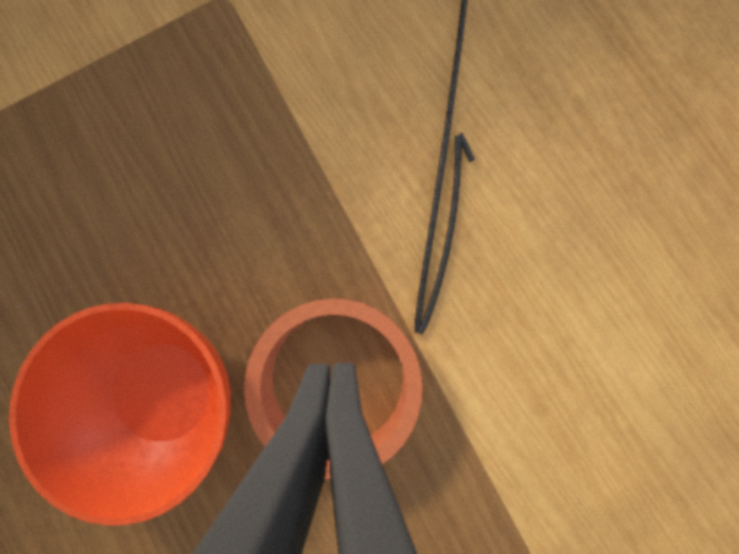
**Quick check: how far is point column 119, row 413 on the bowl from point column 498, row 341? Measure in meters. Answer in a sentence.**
It comes to 0.223 m.

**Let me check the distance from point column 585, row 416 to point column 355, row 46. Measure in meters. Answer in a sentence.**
I get 0.259 m.

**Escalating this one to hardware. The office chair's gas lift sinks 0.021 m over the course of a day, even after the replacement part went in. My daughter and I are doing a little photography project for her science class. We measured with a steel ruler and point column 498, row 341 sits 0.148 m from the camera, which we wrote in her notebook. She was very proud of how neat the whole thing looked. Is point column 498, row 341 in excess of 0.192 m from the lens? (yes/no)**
no

